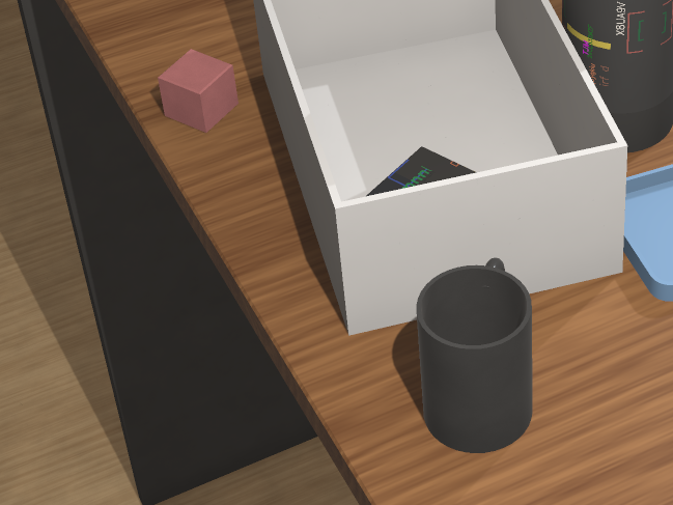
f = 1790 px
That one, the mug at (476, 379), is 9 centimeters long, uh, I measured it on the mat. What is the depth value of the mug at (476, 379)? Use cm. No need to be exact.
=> The camera is 83 centimeters from the mug at (476, 379).
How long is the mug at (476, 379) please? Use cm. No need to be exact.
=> It's 9 centimeters long.
